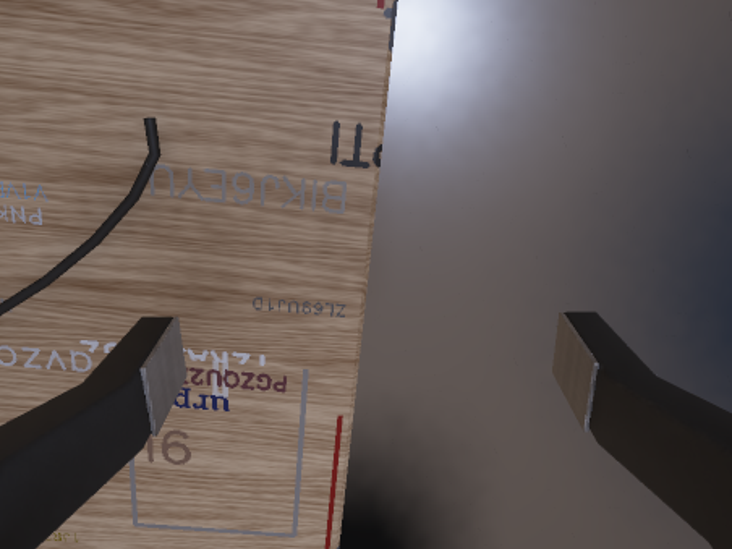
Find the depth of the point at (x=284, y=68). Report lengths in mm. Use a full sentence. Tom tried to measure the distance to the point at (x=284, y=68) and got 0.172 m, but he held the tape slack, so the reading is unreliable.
The range from the camera to the point at (x=284, y=68) is 214 millimeters.
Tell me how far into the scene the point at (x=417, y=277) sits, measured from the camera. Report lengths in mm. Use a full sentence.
The range from the camera to the point at (x=417, y=277) is 1016 millimeters.
